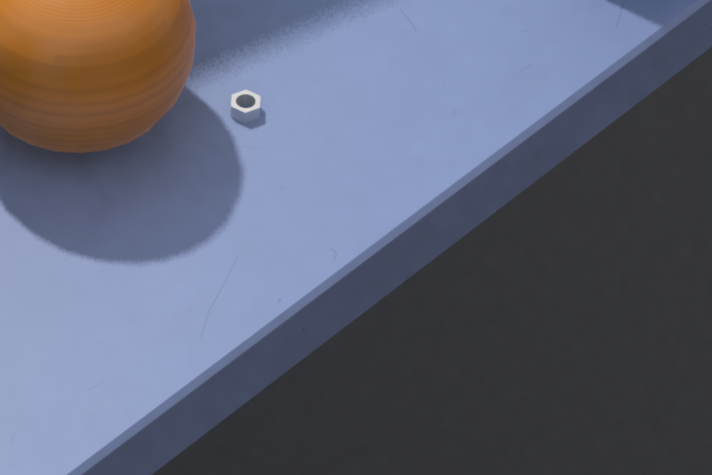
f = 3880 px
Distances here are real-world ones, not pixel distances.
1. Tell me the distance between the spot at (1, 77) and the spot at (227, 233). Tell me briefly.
Approximately 9 centimetres.
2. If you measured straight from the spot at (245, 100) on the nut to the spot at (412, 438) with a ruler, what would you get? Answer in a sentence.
That's roughly 76 centimetres.
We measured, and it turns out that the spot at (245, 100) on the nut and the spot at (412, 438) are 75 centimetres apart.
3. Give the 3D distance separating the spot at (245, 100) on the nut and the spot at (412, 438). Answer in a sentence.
I'll go with the given 75 centimetres.
